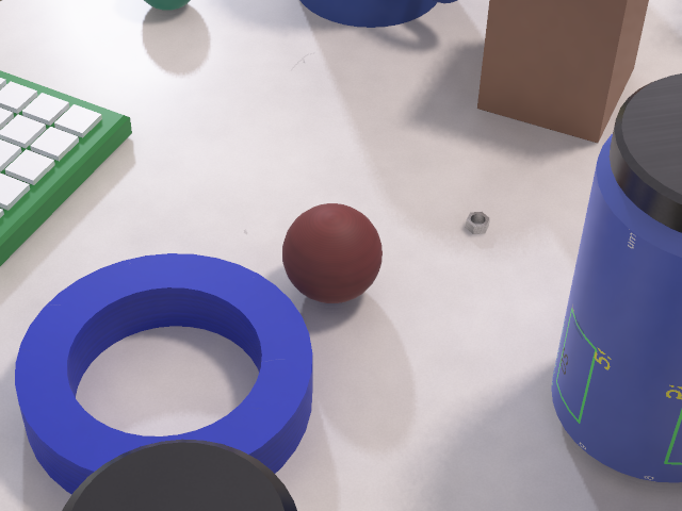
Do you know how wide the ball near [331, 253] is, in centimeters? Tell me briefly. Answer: My estimate is 4.2 centimetres.
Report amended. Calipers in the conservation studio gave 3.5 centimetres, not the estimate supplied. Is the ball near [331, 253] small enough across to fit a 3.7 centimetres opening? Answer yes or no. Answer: yes
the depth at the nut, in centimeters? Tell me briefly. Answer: The depth is 50.5 centimetres.
